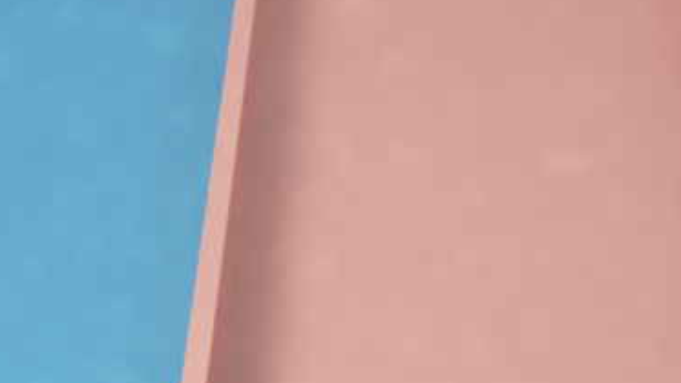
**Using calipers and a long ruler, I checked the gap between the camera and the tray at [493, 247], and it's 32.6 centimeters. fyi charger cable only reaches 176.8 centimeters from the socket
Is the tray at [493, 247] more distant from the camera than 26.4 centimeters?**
yes

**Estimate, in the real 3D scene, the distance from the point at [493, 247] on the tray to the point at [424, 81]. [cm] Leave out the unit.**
7.6

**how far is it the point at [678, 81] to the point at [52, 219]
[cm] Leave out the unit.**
23.9

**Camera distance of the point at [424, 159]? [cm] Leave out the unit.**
34.6

